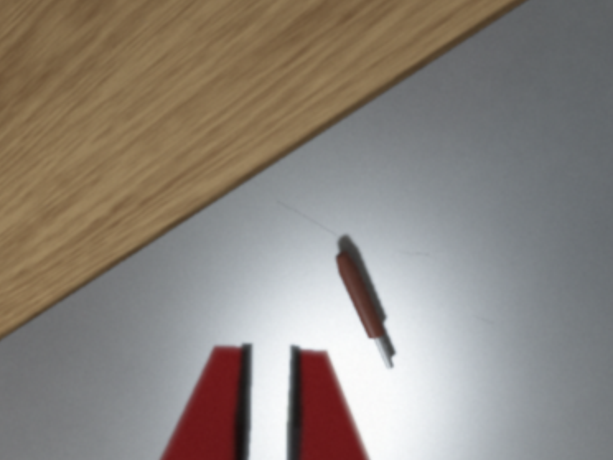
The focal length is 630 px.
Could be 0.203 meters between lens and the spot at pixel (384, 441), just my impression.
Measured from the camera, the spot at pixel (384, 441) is 0.282 meters away.
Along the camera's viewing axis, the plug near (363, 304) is 0.246 meters out.
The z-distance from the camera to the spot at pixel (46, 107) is 0.244 meters.
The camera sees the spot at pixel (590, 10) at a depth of 0.202 meters.
